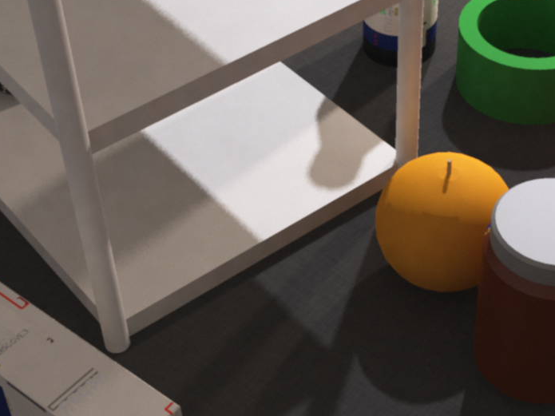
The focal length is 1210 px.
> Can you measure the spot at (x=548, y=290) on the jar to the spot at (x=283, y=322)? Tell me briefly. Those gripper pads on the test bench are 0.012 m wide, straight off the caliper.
approx 0.177 m
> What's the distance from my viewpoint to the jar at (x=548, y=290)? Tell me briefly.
Looks like 0.596 m.
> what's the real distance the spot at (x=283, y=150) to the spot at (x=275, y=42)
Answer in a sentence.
It comes to 0.158 m.
